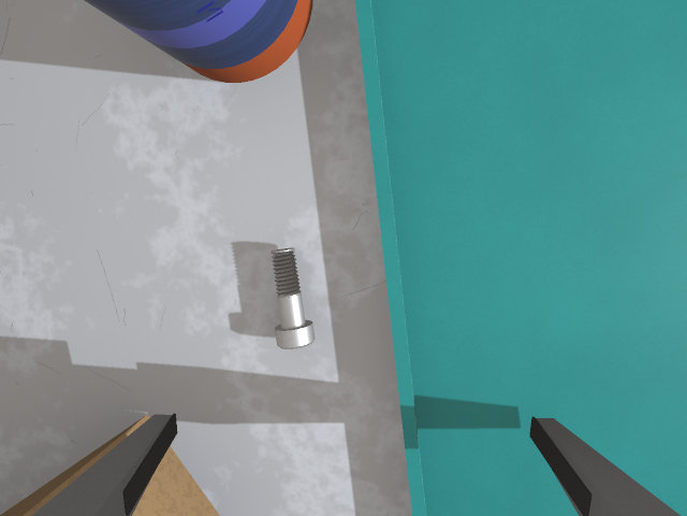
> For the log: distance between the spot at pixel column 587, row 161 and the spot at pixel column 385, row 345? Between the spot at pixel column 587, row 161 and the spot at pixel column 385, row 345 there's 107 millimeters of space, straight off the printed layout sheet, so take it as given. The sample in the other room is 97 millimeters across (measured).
That's given as 107 millimeters.
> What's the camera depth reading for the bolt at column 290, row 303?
That's 179 millimeters.
